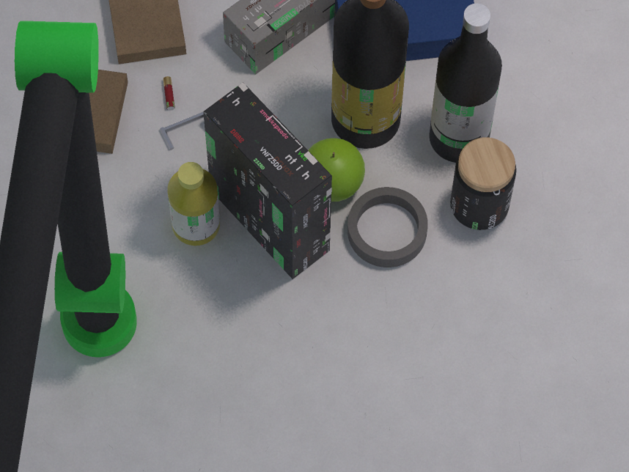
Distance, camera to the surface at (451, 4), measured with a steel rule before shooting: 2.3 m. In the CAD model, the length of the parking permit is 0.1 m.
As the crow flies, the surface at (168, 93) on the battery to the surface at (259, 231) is 0.2 m.
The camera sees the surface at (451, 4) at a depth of 2.3 m.
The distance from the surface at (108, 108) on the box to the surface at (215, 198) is 0.2 m.
